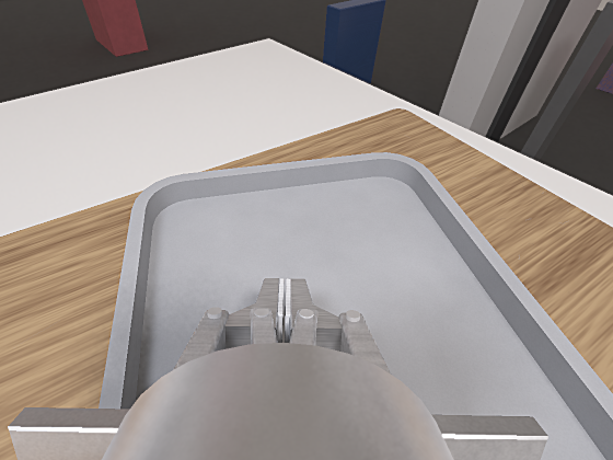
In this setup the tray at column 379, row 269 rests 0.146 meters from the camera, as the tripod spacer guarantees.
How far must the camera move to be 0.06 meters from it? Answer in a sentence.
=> It works out to 0.086 meters.
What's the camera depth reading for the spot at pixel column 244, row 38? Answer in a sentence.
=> It's 1.854 meters away.
